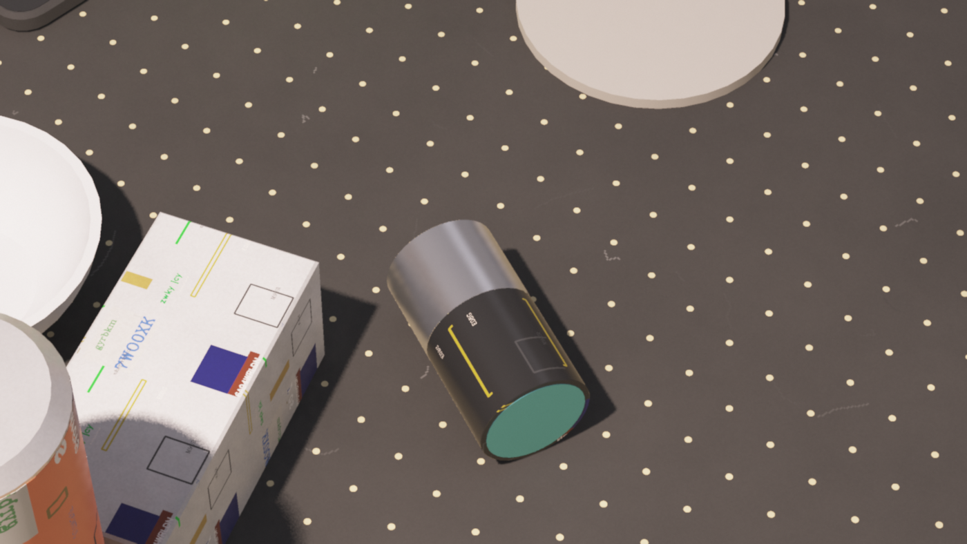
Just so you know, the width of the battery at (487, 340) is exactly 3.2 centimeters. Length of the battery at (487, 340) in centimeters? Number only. 6.8
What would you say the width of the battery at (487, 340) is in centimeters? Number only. 3.2
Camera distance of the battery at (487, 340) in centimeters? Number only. 64.7
